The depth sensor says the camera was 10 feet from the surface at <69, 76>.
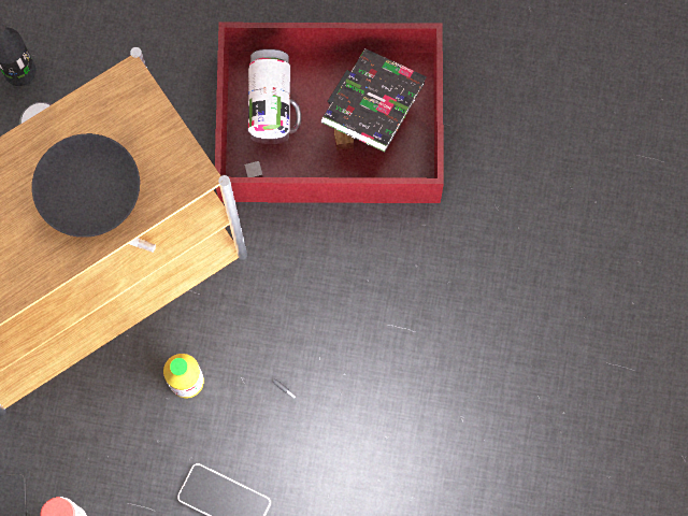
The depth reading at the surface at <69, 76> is 10 feet.
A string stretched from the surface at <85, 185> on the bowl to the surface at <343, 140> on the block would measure 1.9 feet.
